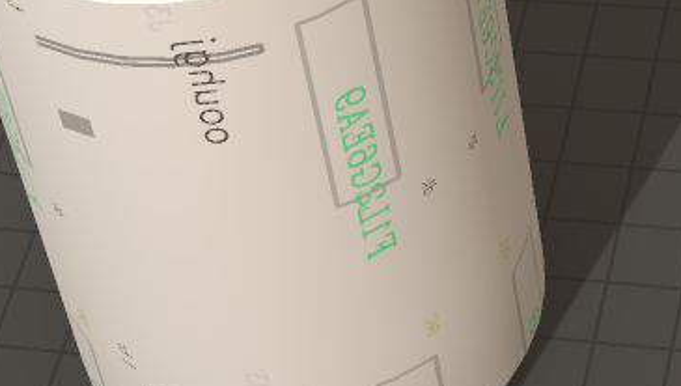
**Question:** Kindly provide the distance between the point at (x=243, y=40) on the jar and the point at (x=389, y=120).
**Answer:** About 1.4 inches.

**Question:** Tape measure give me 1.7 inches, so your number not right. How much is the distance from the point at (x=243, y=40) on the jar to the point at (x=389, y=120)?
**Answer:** 1.7 inches.

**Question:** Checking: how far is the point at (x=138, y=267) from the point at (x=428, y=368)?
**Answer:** About 2.8 inches.

